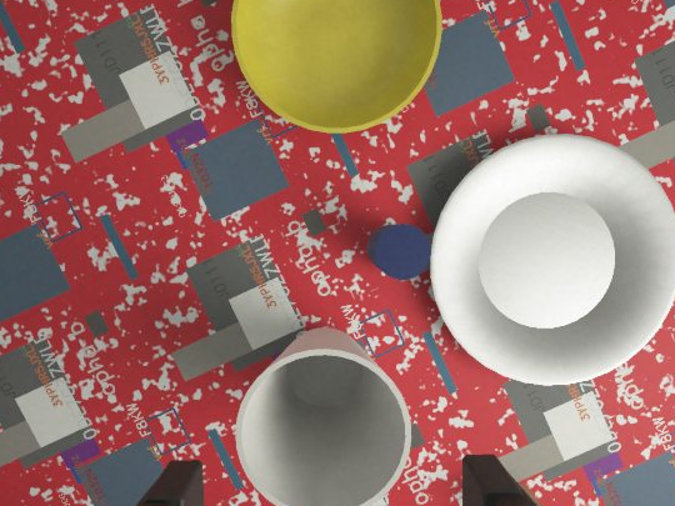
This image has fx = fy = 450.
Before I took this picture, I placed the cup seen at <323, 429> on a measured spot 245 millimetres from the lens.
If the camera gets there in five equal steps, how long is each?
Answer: Going by the figure you gave, it's 49 millimetres.
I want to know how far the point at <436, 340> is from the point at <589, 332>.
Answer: I get 88 millimetres.
